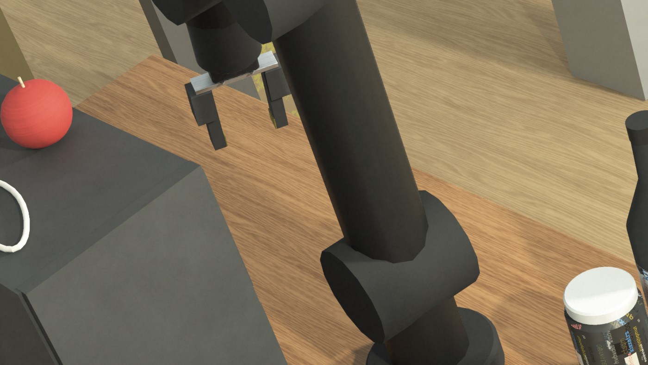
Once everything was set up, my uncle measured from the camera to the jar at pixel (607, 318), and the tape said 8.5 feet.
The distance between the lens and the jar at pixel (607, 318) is 8.5 feet.
